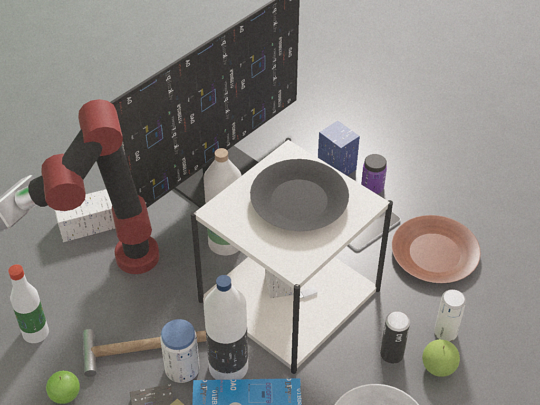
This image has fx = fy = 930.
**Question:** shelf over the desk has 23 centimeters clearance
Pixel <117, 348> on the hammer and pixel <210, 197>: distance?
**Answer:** 40 centimeters

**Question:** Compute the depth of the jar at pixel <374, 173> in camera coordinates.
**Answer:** 237 centimeters

